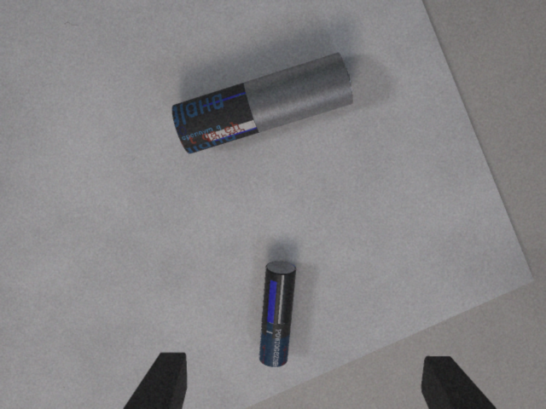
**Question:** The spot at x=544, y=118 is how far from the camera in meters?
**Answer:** 0.217

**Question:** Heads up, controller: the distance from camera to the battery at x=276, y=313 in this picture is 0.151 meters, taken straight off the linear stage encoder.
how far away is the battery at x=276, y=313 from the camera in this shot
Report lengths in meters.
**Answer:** 0.151

